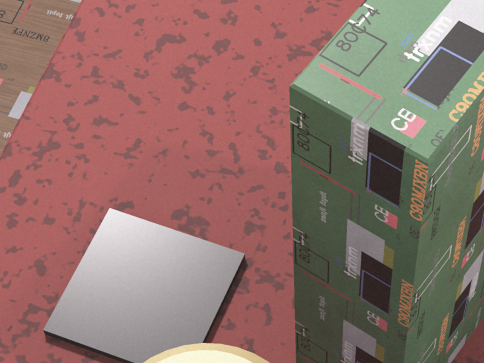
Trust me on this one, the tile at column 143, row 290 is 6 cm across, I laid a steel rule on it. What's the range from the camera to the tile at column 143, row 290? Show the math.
Actual size = 6.0 cm (as stated)
Opposite edges: (76, 269), (215, 319)
Size in pixels = sqrt((215 - 76)^2 + (319 - 269)^2) = 148 px
Focal length ≈ 1390 px
Depth = focal length * actual size / size in pixels = 1390 * 6.0 / 148 = 56.4 cm
